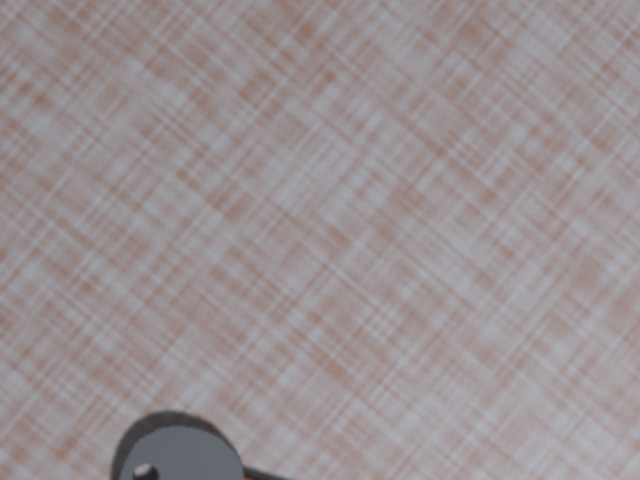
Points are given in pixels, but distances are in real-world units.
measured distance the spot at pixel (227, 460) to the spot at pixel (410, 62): 6.6 cm
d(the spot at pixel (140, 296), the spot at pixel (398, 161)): 4.4 cm
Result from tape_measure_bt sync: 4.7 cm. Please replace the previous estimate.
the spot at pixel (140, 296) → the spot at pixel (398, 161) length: 4.7 cm
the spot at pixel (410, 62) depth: 20.9 cm
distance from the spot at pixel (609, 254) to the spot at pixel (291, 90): 5.9 cm
